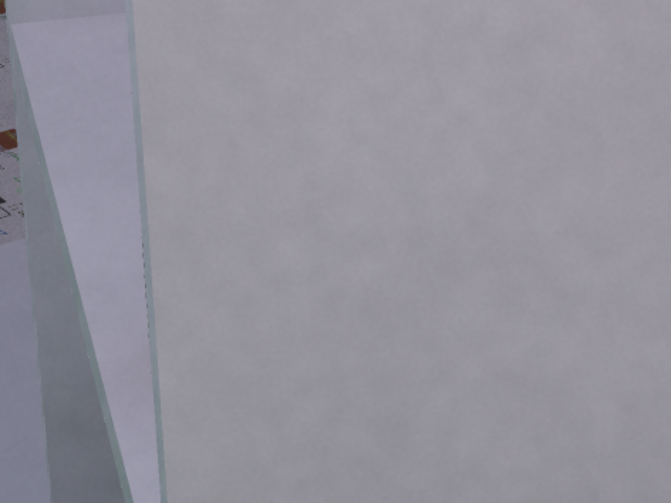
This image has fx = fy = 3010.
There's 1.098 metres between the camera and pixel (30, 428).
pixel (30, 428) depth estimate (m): 1.098
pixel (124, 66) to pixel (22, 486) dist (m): 0.281
